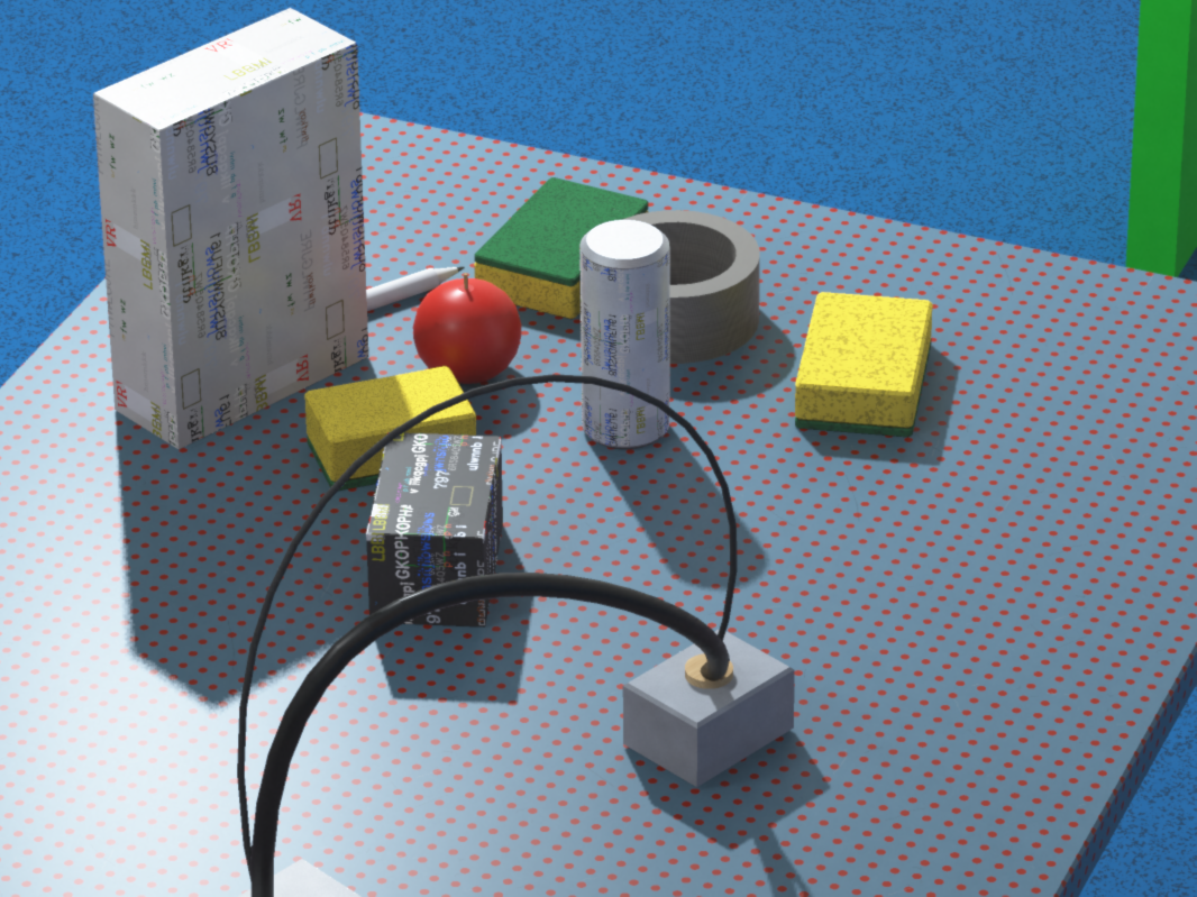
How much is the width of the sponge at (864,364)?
0.08 m
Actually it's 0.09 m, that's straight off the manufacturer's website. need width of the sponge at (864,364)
0.09 m
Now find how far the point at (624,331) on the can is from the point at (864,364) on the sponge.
0.19 m
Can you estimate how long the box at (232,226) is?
0.28 m
